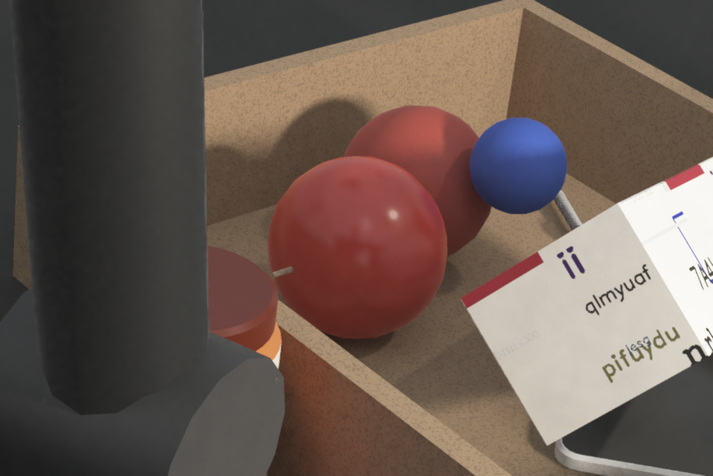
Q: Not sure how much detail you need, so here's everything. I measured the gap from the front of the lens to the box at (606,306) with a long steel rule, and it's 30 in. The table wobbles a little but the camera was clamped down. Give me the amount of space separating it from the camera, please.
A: 30 in.
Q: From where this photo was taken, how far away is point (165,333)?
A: 20.2 in.
